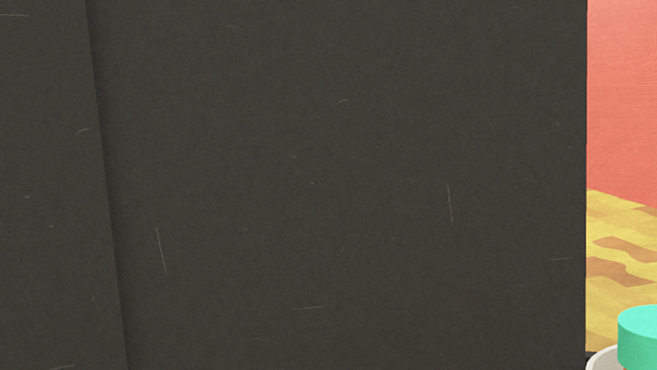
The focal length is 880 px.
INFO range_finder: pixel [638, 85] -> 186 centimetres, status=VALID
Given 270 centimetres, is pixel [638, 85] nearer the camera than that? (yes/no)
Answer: yes
